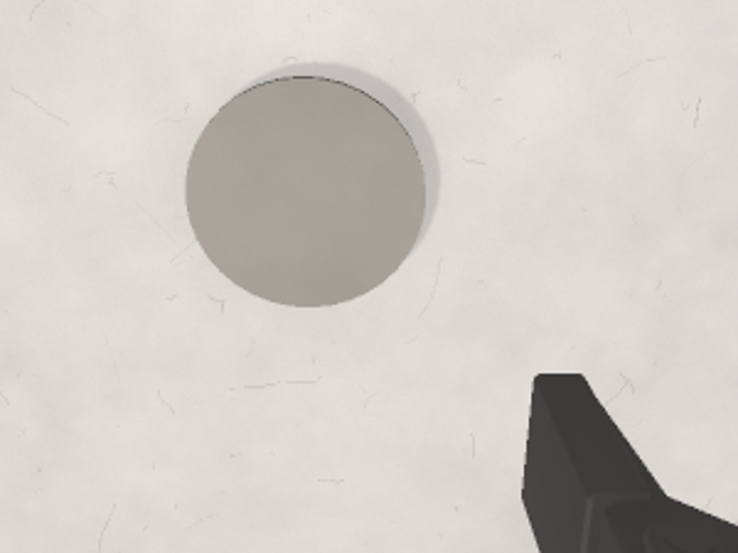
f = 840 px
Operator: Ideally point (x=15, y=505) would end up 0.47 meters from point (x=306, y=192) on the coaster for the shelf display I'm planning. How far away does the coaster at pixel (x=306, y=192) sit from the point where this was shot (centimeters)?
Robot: 31 centimetres
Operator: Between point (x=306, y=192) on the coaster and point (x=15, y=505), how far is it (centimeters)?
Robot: 20.1 centimetres
